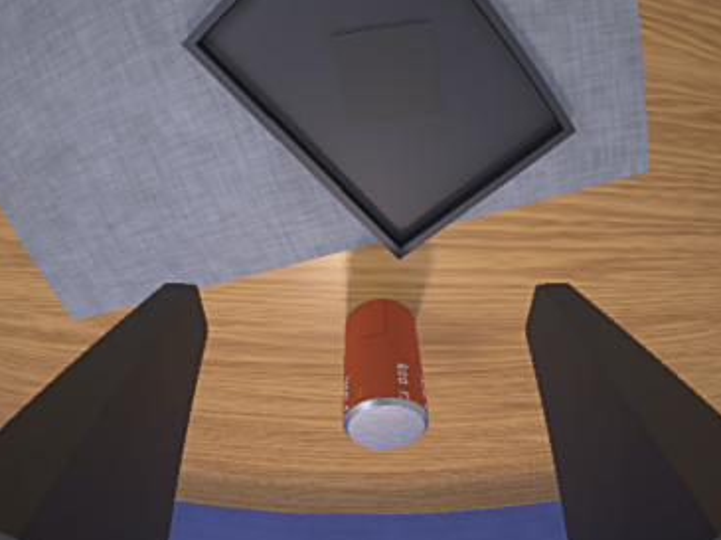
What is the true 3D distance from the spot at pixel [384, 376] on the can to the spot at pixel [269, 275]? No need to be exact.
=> Roughly 5 inches.
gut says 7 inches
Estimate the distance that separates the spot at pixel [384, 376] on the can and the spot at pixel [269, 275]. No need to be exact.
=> Roughly 5 inches.
